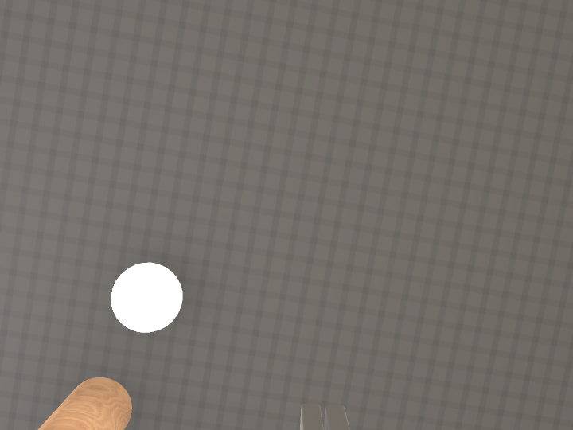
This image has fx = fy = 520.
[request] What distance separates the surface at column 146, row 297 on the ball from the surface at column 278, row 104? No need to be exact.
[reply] 10 cm
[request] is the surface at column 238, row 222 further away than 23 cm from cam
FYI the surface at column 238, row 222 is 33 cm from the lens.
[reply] yes
